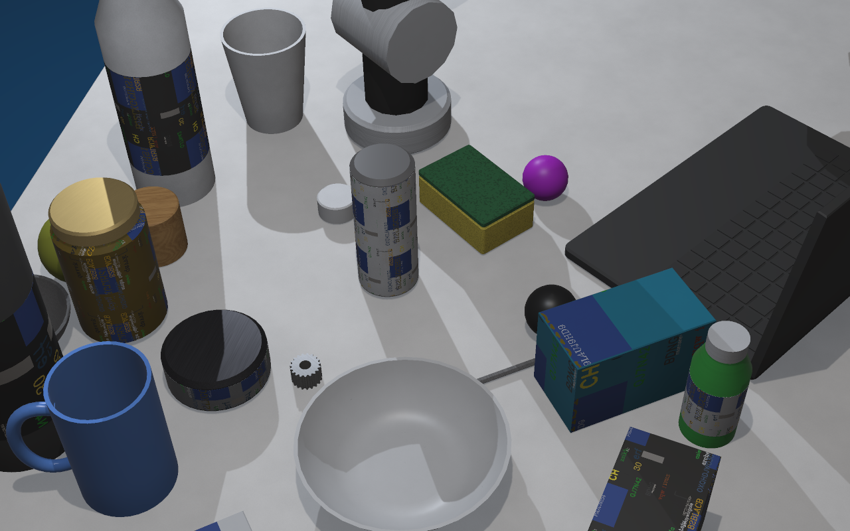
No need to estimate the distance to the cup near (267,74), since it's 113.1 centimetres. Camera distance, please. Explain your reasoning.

Distance = 113.1 cm (from the question)
No estimate is needed, so the answer is 113.1 cm.
